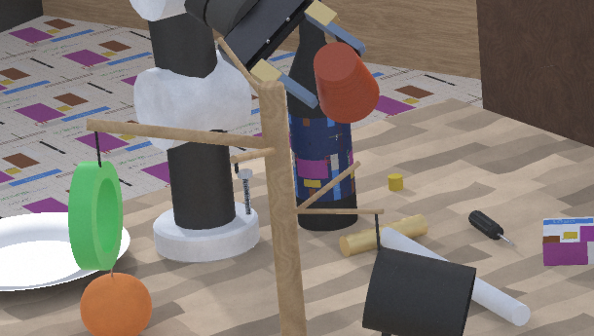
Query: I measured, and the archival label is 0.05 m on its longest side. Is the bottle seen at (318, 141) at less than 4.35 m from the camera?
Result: Yes.
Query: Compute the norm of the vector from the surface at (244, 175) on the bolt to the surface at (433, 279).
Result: I'd say 0.24 m.
